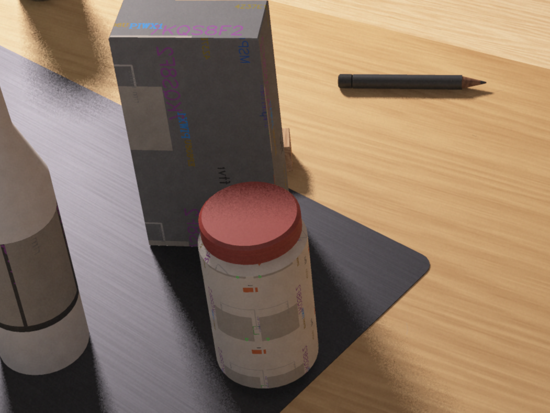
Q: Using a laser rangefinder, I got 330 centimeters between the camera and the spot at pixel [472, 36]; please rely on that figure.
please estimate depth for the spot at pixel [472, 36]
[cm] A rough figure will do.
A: From what you told me, 330 centimeters.
